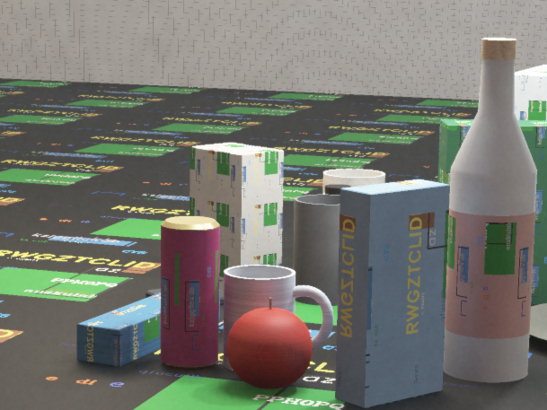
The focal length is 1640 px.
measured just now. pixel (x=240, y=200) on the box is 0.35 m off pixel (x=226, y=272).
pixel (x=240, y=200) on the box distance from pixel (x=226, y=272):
0.35 m
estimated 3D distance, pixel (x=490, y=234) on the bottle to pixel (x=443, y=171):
0.33 m
